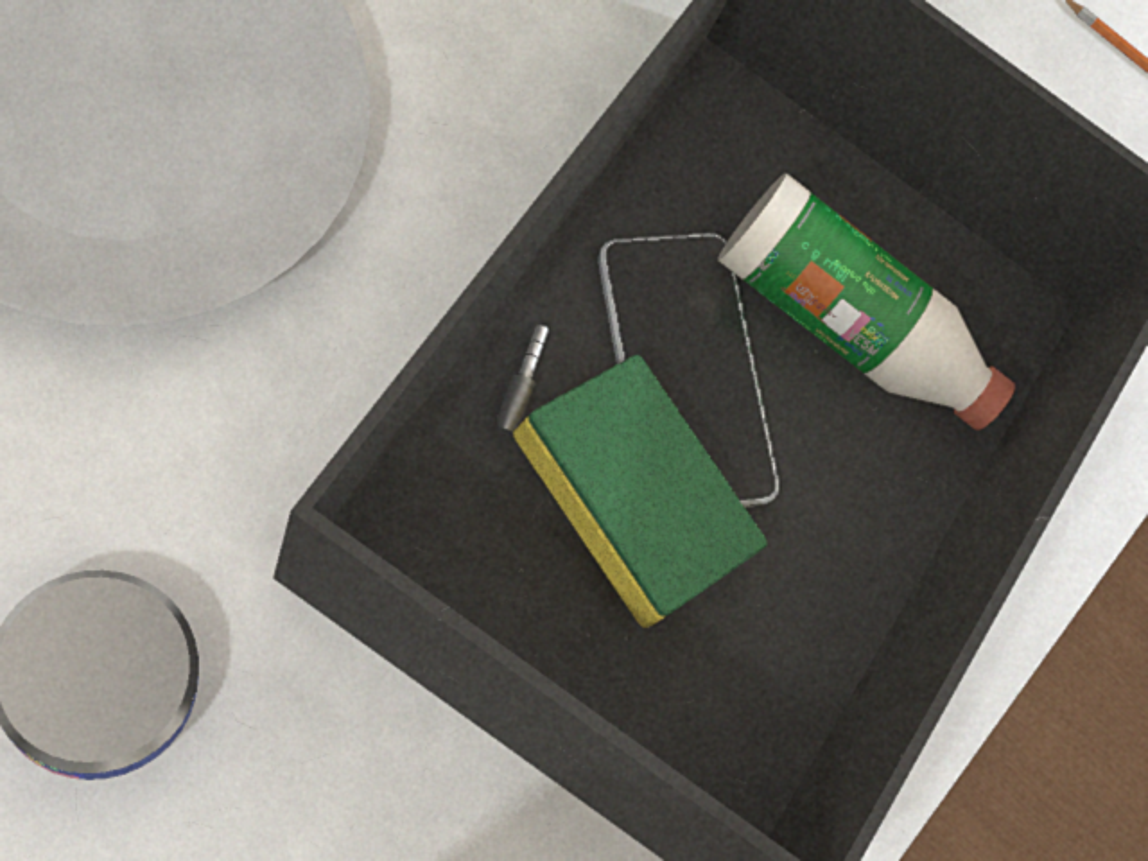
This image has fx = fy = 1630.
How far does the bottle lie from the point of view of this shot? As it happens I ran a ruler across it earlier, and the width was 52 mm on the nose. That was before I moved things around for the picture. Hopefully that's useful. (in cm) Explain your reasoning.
Real size ≈ 5.2 cm, as given
Edges: (841, 354), (907, 269)
Size in pixels = √((907 - 841)² + (354 - 269)²) = 108 px
Distance from the camera = focal length · real size / size in pixels = 1630 · 5.2 / 108 = 78.5 cm
